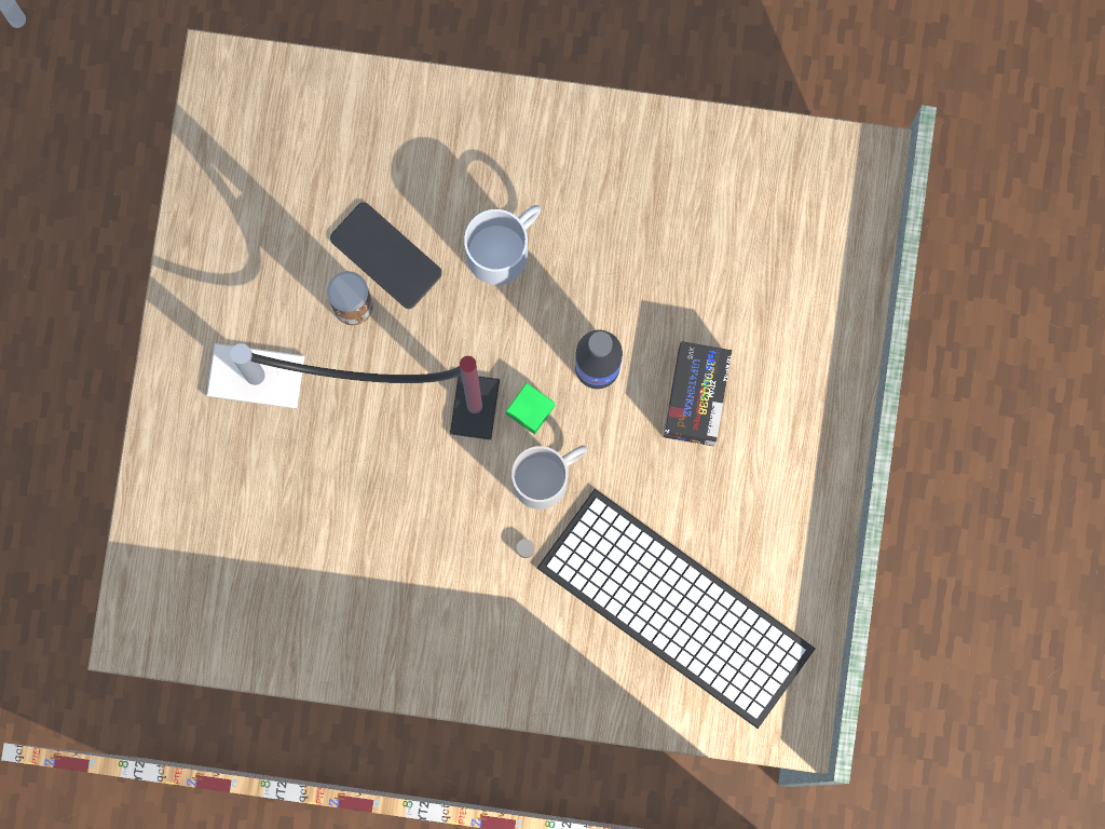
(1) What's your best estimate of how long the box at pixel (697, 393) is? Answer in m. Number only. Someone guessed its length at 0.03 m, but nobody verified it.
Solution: 0.13
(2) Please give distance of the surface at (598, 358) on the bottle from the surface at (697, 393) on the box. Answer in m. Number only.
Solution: 0.18
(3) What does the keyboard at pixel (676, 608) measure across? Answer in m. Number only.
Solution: 0.13
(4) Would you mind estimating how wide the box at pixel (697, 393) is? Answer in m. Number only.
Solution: 0.07
